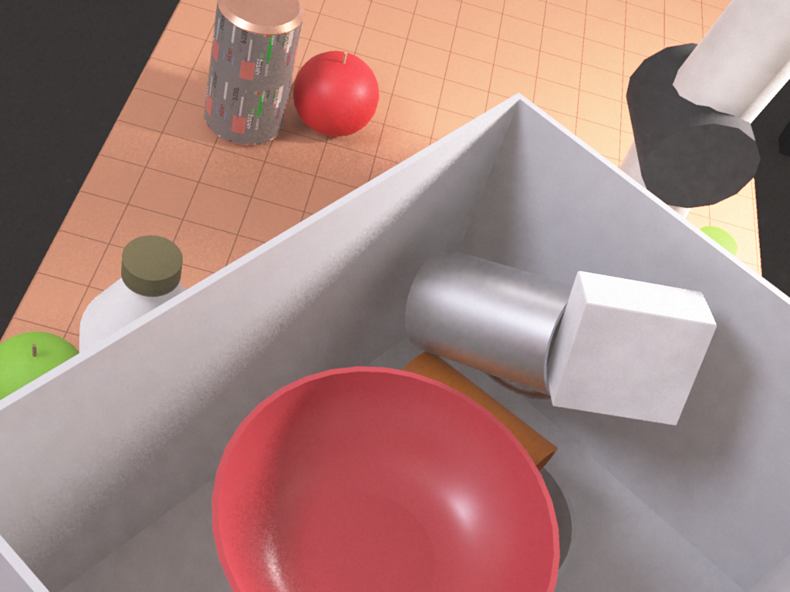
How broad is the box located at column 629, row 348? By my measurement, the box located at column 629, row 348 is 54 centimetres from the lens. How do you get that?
Depth ~ 54.0 cm (given)
Endpoints: (556, 336), (701, 361)
Span in pixels = sqrt((701 - 556)**2 + (361 - 336)**2) = 147 px
Focal length ~ 1100 px
Real span = depth * span in pixels / focal length = 54.0 * 147 / 1100 = 7.2 cm
